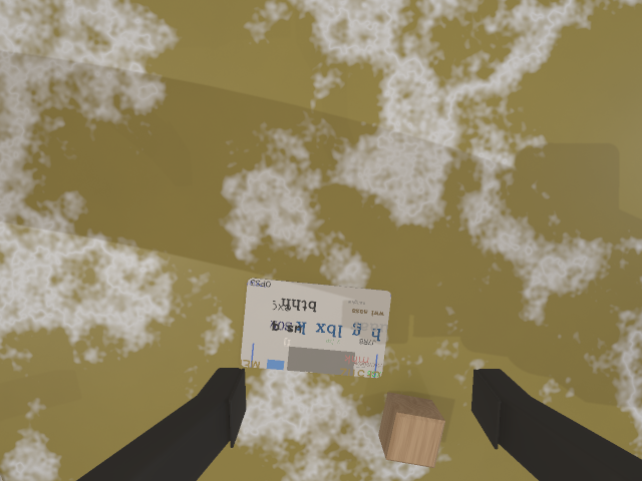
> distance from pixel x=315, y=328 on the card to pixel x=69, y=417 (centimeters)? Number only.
15.7
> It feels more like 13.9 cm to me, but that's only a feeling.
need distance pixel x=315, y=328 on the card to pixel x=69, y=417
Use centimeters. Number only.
15.7
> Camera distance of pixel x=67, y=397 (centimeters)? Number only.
24.4
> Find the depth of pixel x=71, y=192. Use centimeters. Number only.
23.4
